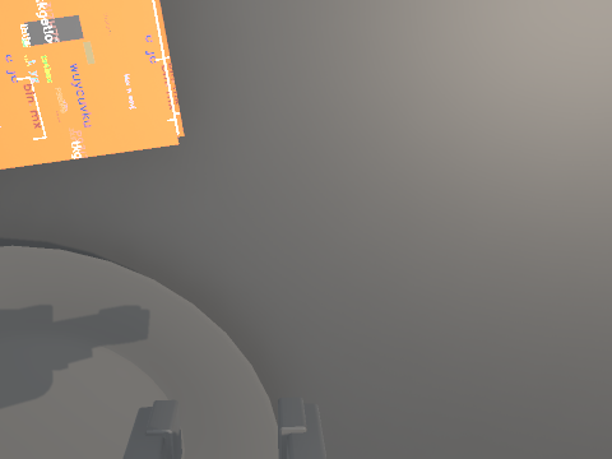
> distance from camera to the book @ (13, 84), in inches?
approx. 8.5 in
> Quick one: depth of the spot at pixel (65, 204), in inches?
approx. 10.1 in
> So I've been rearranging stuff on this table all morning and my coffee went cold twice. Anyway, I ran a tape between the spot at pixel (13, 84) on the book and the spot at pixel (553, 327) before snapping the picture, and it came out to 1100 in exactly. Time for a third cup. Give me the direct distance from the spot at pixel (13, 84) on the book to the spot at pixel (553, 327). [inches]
It looks closer to 10.7 in, so I'd double-check that 1100 in.
